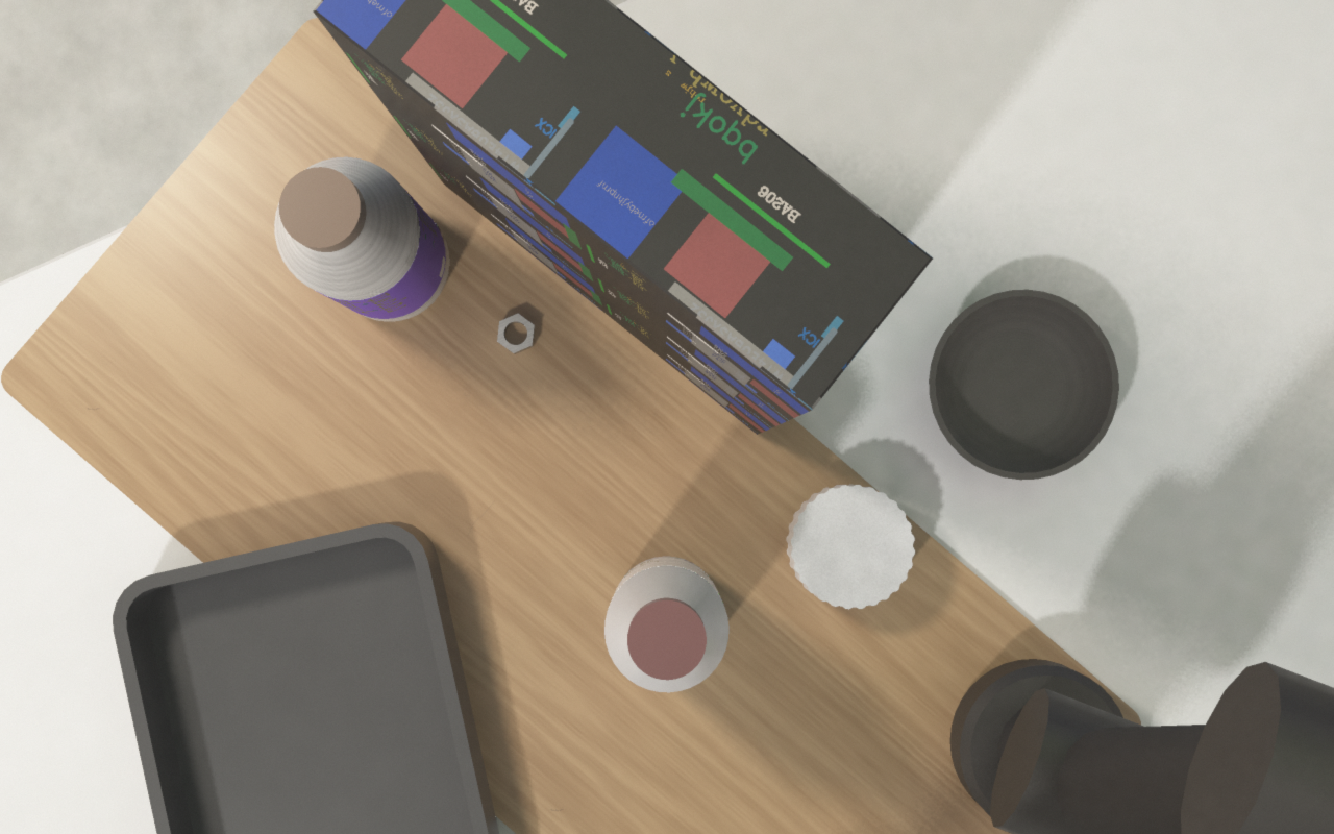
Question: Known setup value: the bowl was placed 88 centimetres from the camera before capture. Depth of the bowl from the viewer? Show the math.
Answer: Depth ~ 88.0 cm (given)
Answer: 88.0 cm
